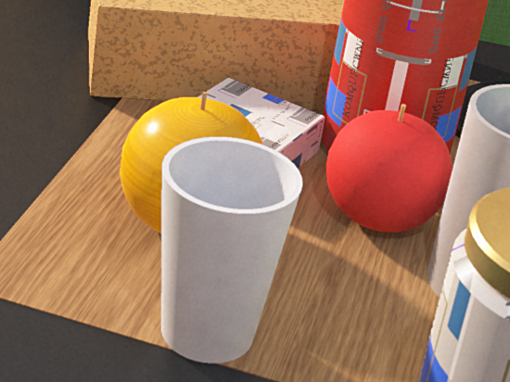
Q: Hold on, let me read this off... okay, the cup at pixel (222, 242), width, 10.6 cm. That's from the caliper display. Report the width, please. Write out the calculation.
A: Actual size = 10.6 cm (from the question)
So the width is 10.6 cm.
